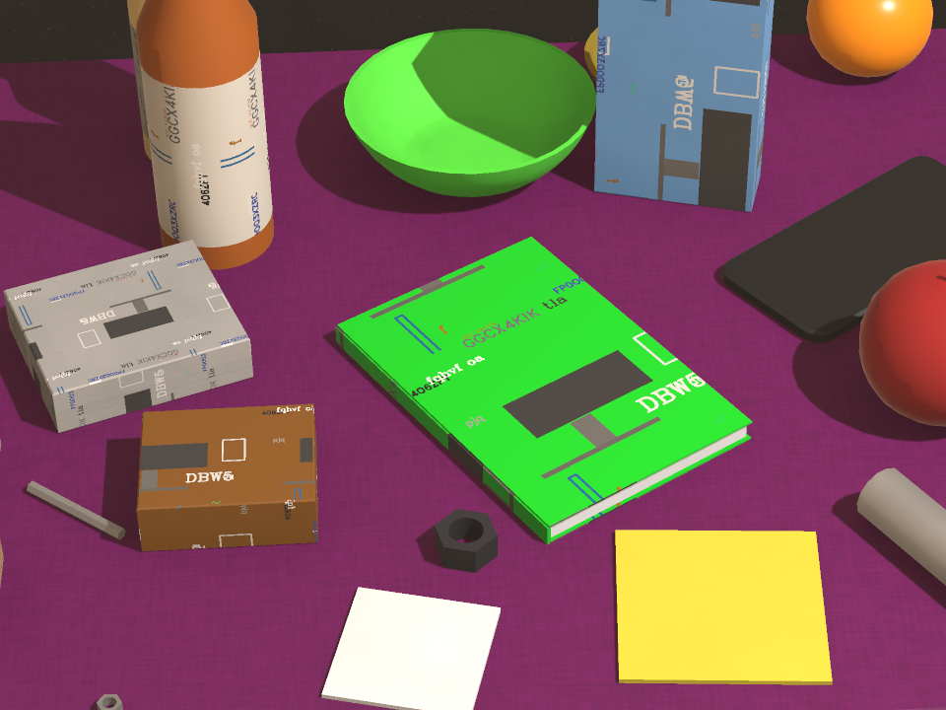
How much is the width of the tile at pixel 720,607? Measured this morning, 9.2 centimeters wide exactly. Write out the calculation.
Physical span ≈ 9.2 cm, as given
So the width is 9.2 cm.
